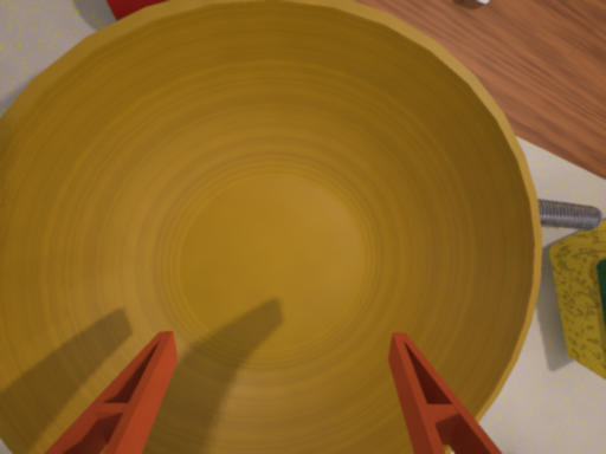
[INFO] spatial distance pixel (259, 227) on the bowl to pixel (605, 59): 18cm
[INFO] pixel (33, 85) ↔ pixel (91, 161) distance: 3cm
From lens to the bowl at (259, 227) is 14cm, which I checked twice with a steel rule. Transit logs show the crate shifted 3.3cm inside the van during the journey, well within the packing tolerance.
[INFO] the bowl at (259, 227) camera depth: 14cm
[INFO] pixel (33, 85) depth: 8cm
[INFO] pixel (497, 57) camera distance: 15cm
